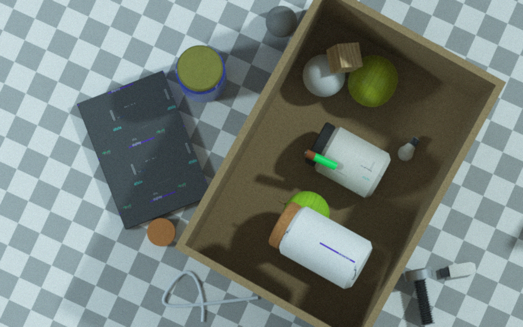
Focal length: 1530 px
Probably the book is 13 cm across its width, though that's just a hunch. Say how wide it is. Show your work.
Depth ≈ 205.3 cm
Opposite edges: (101, 166), (187, 133)
Apparent size = √((187 − 101)² + (166 − 133)²) = 92 px
Real size = depth × apparent size / focal length = 205.3 × 92 / 1530 = 12.3 cm
